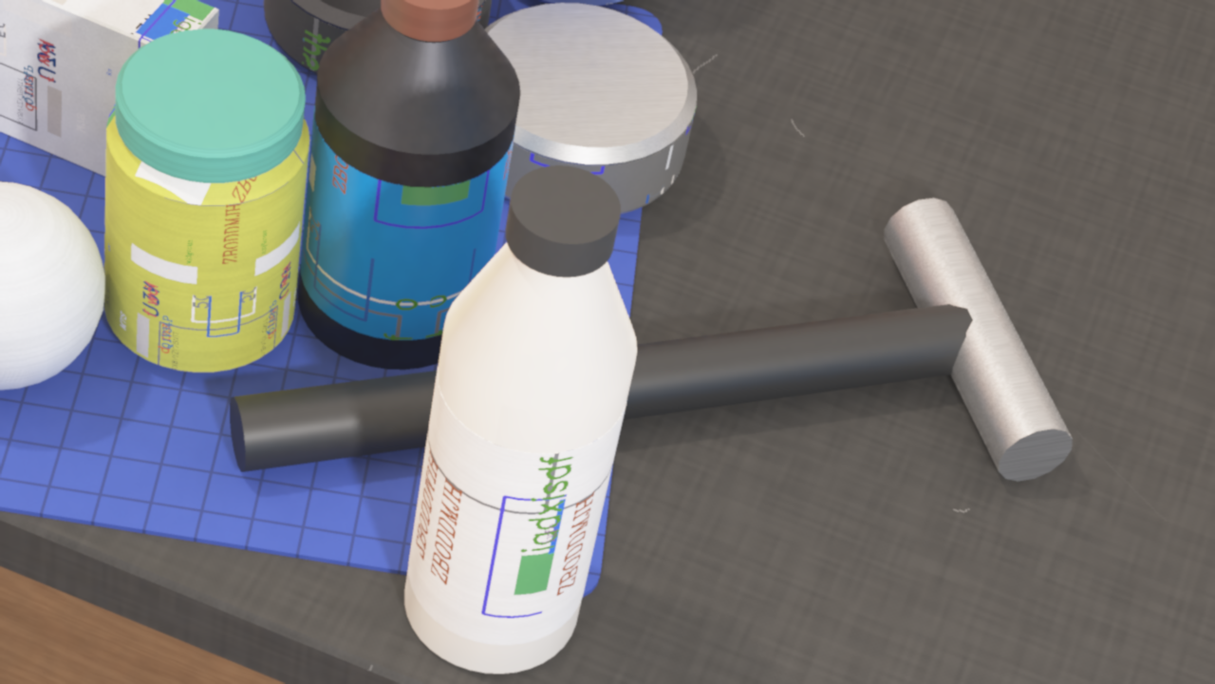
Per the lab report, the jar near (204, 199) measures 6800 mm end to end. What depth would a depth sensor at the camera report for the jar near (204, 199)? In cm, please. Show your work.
6800 mm can't be right, so I'll go by the picture.
Real size ≈ 11.4 cm
Edges: (201, 372), (210, 30)
Size in the image = sqrt((210 - 201)^2 + (372 - 30)^2) = 342 px
Focal length ≈ 2770 px
Distance = focal length * real size / size in the image = 2770 * 11.4 / 342 = 92.3 cm
